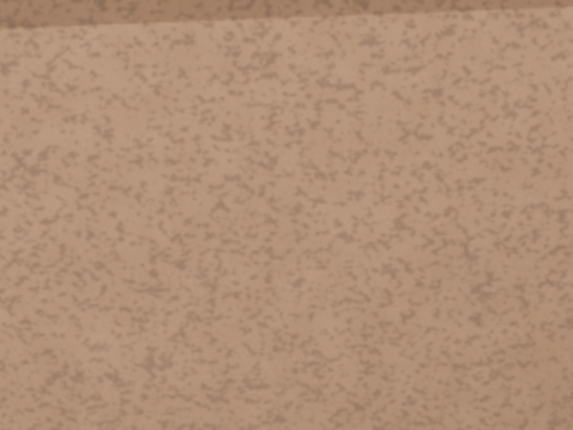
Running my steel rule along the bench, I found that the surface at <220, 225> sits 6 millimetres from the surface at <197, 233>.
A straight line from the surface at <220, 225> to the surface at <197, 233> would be 6 millimetres long.
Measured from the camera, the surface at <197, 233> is 538 millimetres away.
